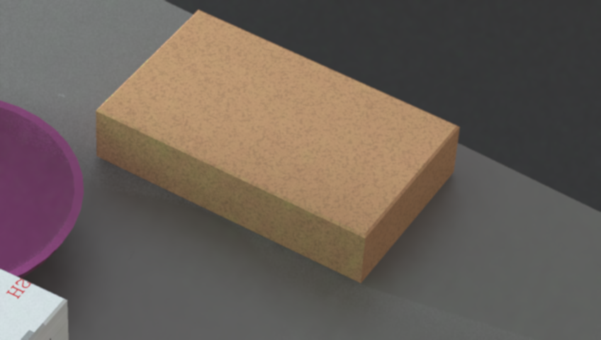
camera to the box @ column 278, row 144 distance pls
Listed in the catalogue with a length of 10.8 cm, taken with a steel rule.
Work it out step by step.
True size = 10.8 cm (from the question)
Edge pixels: (134, 72), (420, 210)
Apparent size = √((420 − 134)² + (210 − 72)²) = 318 px
Focal length ≈ 2450 px
Depth = focal length × true size / apparent size = 2450 × 10.8 / 318 = 83.2 cm
